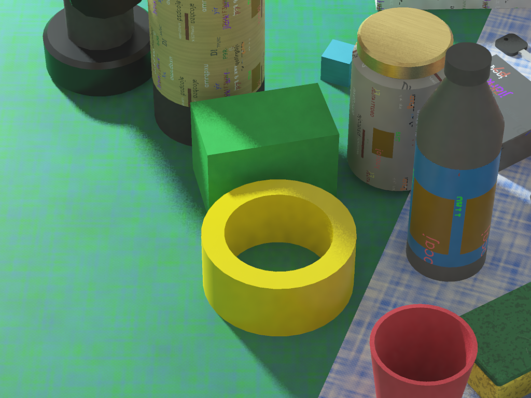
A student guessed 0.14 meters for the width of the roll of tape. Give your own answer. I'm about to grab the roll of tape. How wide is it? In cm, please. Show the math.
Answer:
Depth ~ 108.9 cm
Opposite edges: (202, 257), (354, 257)
Span in pixels = 354 - 202 = 152 px
Focal length ~ 1580 px
True span = depth * span in pixels / focal length = 108.9 * 152 / 1580 = 10.5 cm
